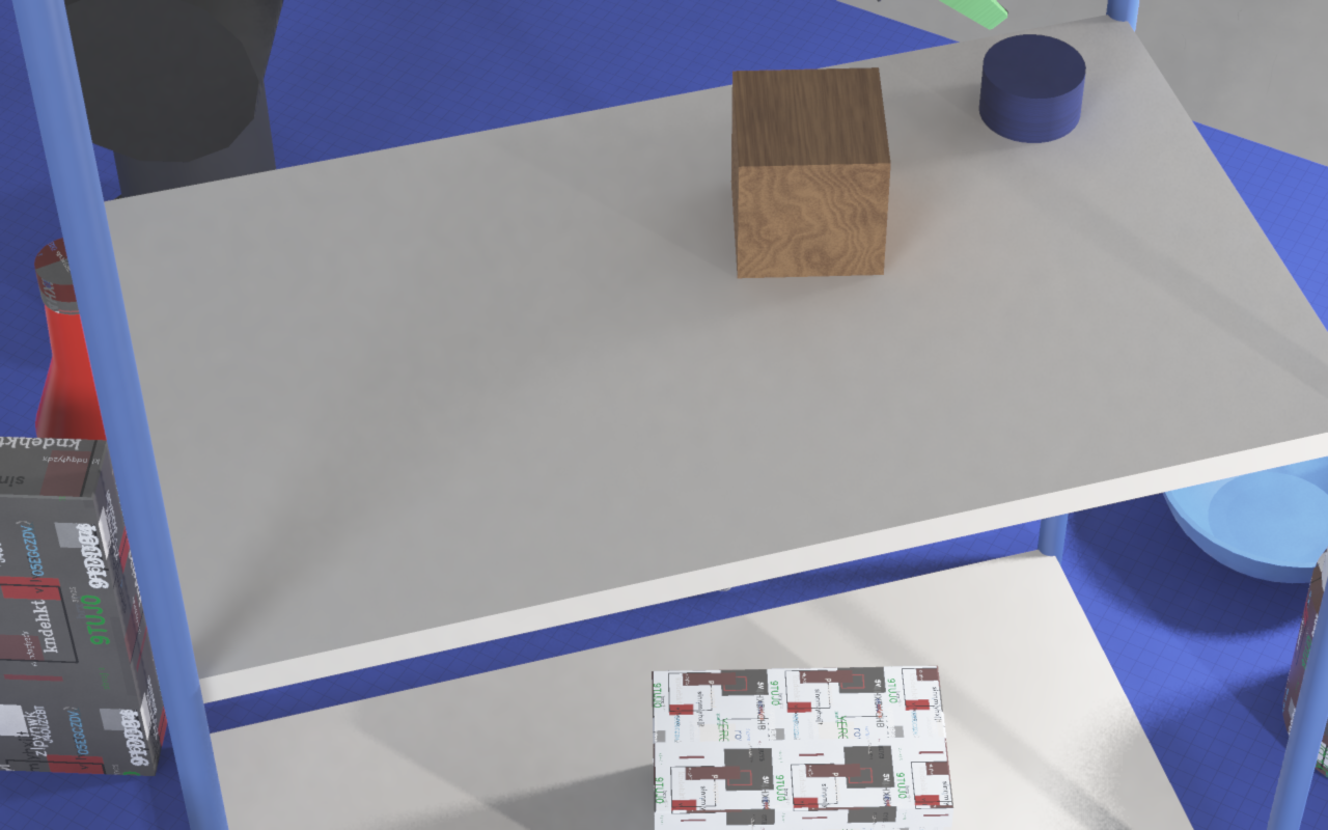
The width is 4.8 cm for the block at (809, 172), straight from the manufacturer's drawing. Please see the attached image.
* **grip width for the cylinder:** 3.3 cm.
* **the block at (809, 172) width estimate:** 4.8 cm.
